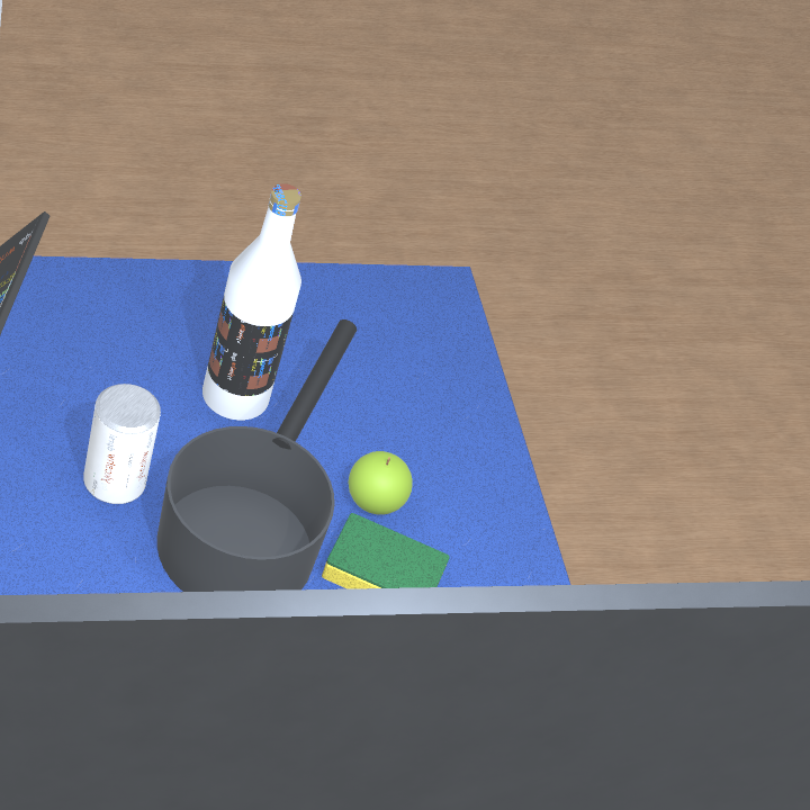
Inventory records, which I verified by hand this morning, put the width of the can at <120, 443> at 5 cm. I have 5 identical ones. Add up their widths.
That would be 25 cm.
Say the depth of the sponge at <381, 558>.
In camera coordinates, the sponge at <381, 558> has a depth of 145 cm.
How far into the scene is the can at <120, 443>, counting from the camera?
The z-distance from the camera to the can at <120, 443> is 141 cm.
